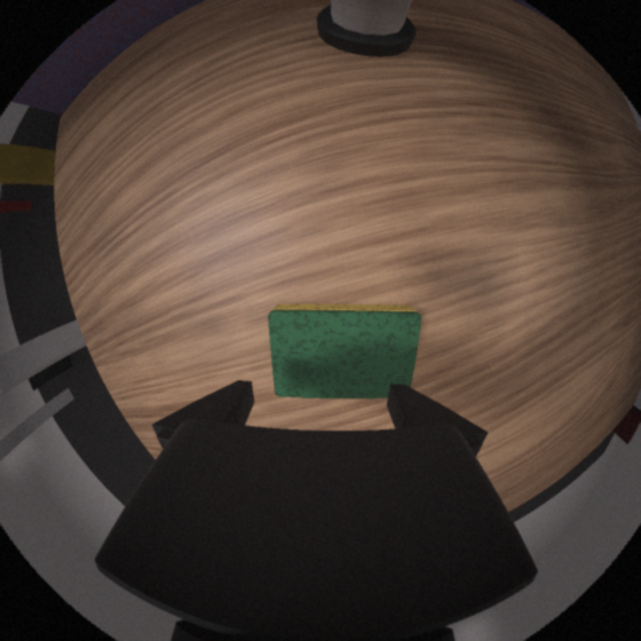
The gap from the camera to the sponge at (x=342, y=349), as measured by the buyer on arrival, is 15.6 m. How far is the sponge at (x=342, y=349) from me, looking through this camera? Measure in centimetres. It looks closer to 15.6cm, so I'd double-check that 15.6 m.
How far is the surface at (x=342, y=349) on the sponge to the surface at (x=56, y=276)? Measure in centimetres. Approximately 235.2cm.
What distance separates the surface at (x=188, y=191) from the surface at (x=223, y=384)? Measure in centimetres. Approximately 17.2cm.
